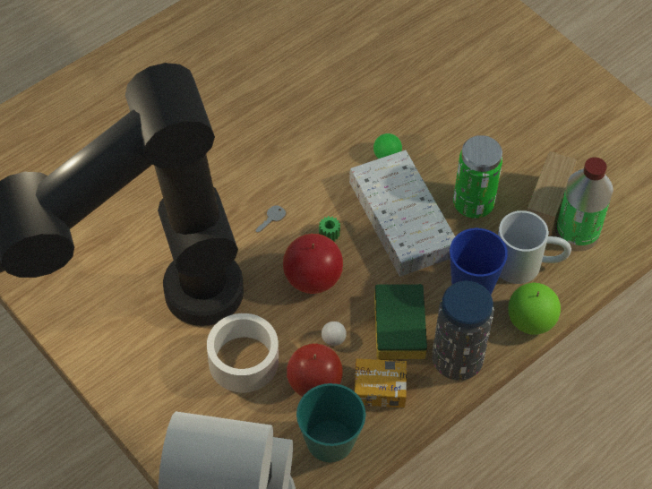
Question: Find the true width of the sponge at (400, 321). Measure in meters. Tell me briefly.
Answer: 0.07 m, roughly.

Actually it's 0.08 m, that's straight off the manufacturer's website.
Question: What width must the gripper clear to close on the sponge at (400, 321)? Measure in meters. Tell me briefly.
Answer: 0.08 m

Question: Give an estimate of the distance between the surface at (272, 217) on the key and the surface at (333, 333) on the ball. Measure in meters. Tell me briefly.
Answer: 0.27 m

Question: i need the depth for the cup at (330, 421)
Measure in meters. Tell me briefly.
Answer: It's 2.27 m away.

